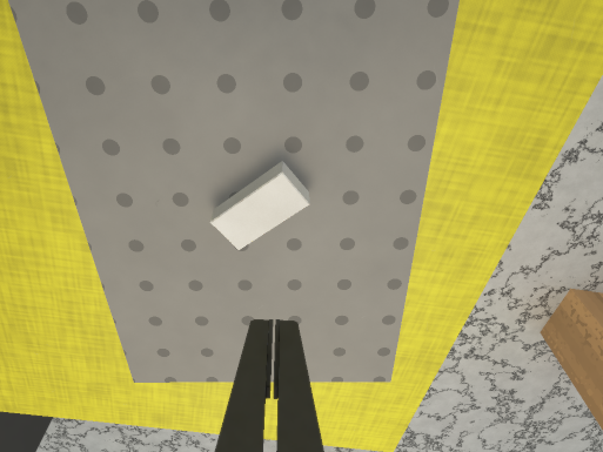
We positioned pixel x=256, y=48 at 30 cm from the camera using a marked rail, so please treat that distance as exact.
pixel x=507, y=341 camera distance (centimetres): 216.1
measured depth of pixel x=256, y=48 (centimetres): 30
